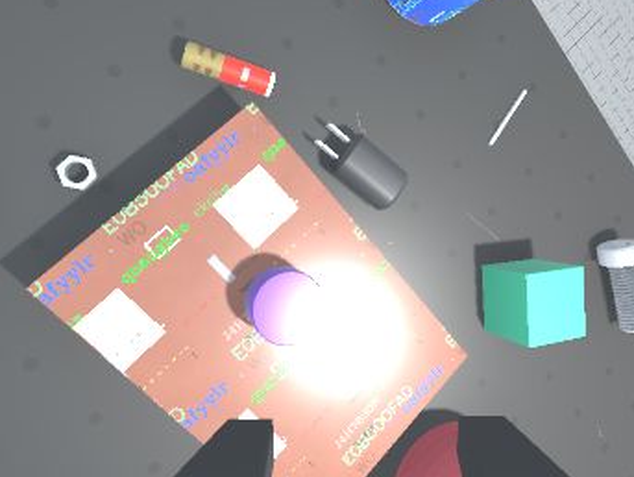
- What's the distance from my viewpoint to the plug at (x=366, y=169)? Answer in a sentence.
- The plug at (x=366, y=169) sits 11.5in from the camera.
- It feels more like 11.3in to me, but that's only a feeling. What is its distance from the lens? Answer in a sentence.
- The plug at (x=366, y=169) has a depth from the camera of 11.5in.
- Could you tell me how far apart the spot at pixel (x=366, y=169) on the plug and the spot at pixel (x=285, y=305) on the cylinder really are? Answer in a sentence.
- The distance from the spot at pixel (x=366, y=169) on the plug to the spot at pixel (x=285, y=305) on the cylinder is 3.8in.
